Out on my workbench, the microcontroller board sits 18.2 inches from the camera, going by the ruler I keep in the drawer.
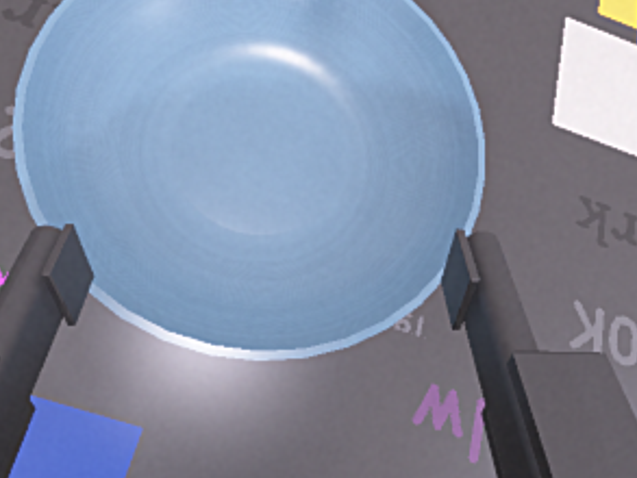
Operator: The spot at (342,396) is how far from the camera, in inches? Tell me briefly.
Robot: Depth: 8.6 inches.
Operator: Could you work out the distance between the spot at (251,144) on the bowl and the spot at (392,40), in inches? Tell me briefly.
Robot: It comes to 3.2 inches.
